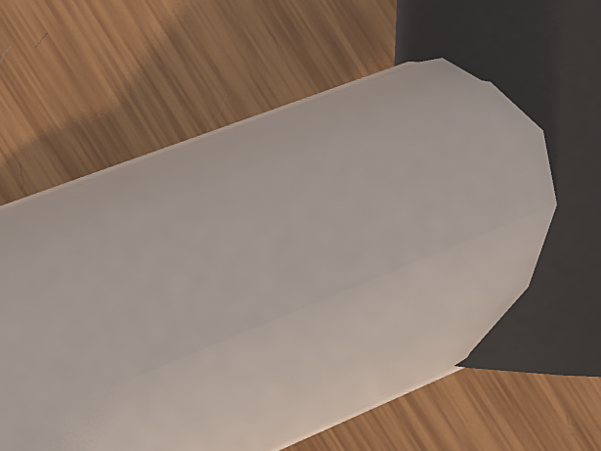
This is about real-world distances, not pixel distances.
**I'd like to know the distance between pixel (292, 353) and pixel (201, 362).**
Looks like 0.8 in.

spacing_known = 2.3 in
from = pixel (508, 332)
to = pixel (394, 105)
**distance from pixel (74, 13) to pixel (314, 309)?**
15.5 in

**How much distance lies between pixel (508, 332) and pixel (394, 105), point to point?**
I get 2.3 in.

